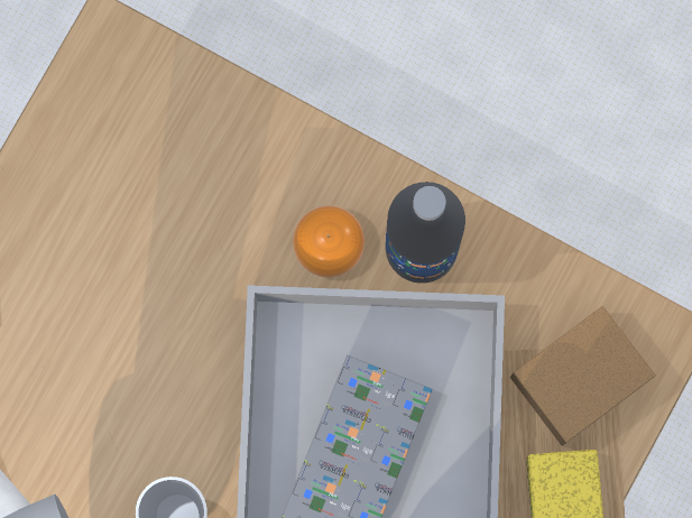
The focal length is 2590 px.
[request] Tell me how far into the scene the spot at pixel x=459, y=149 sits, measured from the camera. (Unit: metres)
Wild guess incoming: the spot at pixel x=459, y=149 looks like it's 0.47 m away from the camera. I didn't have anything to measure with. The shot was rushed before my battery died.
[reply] Depth: 3.41 m.
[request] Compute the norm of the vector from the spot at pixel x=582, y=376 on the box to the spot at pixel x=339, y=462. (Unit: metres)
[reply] It comes to 0.26 m.
